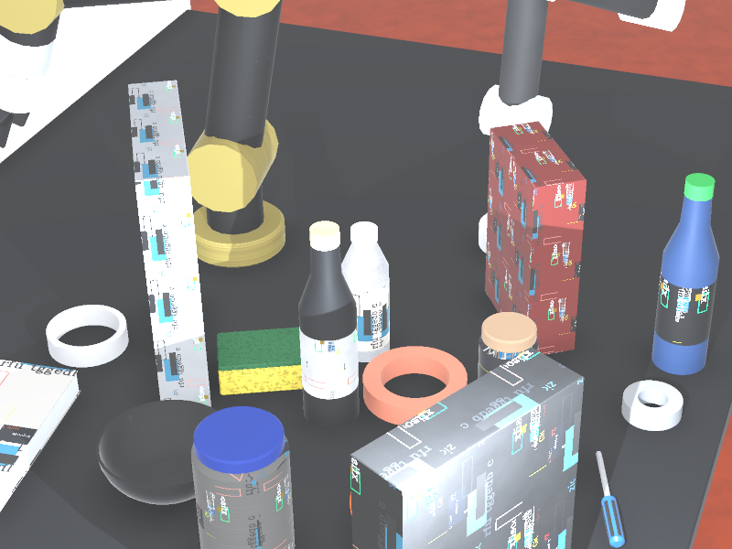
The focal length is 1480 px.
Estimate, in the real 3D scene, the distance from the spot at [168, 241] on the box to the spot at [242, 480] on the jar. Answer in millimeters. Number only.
289
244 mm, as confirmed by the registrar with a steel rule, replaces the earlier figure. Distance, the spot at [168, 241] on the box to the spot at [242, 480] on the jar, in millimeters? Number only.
244
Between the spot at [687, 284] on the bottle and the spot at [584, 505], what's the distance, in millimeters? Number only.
233
